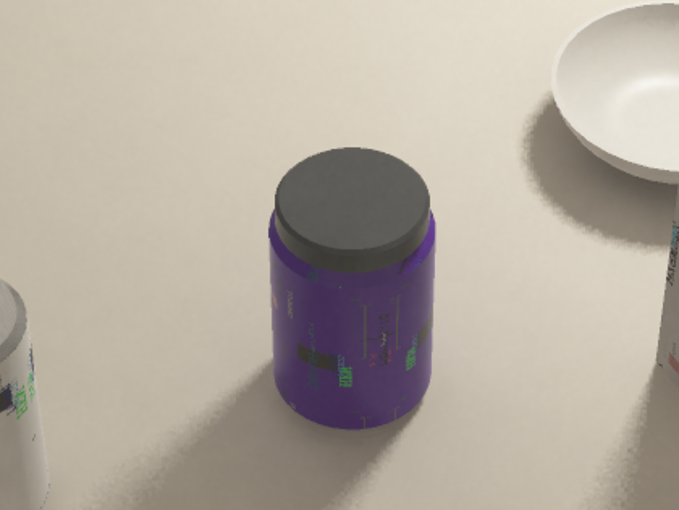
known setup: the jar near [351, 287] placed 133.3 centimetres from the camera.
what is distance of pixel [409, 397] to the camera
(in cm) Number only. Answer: 141.6
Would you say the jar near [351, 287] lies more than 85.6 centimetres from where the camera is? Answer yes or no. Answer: yes
